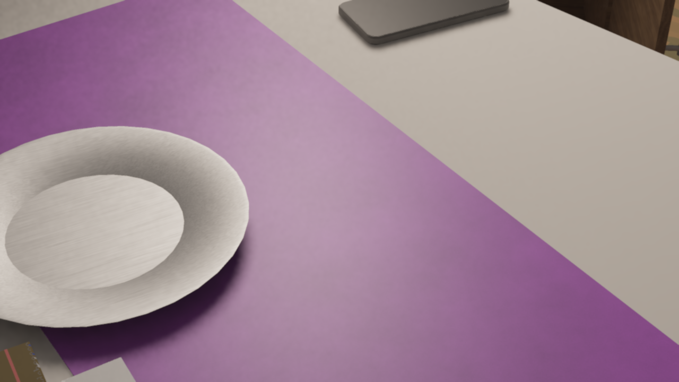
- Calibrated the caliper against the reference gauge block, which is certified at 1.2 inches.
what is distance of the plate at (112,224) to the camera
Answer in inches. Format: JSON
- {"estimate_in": 30.7}
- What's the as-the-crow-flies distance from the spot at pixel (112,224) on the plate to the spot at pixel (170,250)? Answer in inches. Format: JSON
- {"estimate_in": 2}
